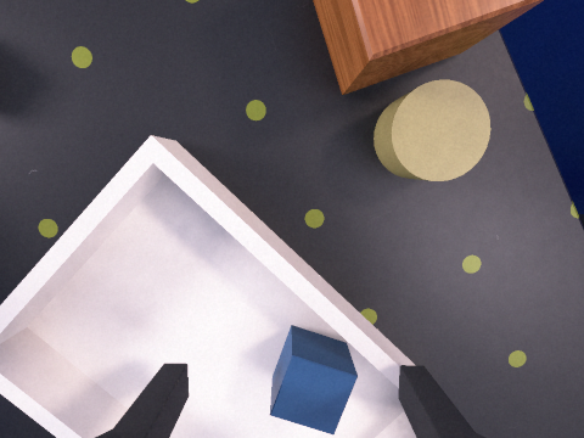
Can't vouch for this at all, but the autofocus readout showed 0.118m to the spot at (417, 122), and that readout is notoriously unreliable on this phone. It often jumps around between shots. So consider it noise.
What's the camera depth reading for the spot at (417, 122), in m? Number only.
0.122
